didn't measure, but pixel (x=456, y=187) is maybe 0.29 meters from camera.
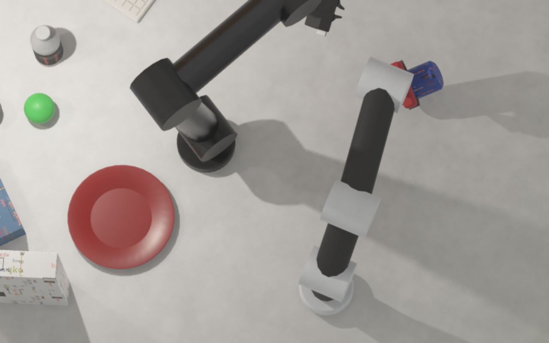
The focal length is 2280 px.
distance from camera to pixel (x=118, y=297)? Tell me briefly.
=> Somewhere near 4.81 meters.
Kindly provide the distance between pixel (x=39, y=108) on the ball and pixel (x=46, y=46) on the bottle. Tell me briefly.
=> They're about 0.13 meters apart.
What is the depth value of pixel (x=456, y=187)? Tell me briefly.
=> Approximately 4.87 meters.
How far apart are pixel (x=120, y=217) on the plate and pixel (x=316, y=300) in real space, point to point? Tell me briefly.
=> Somewhere around 0.46 meters.
